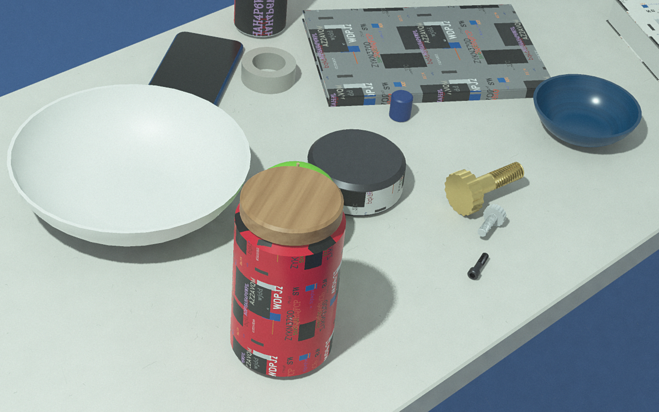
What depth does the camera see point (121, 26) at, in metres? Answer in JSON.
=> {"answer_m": 2.697}
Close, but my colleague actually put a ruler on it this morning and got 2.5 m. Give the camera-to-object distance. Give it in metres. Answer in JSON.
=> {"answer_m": 2.5}
